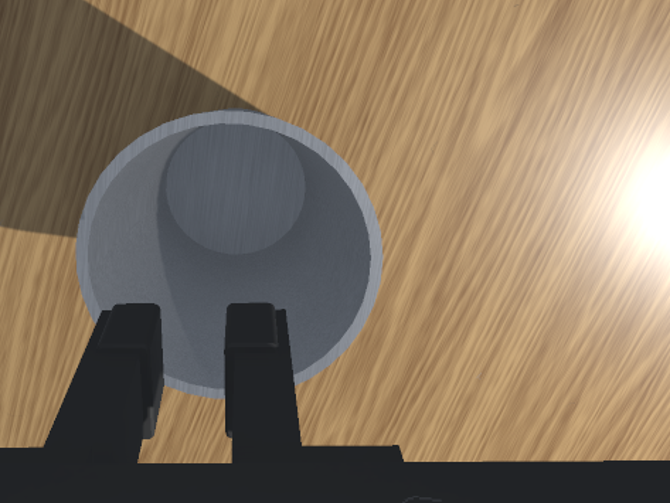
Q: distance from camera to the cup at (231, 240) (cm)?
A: 26.3 cm
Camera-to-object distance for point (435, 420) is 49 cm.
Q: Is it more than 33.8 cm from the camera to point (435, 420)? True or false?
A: true
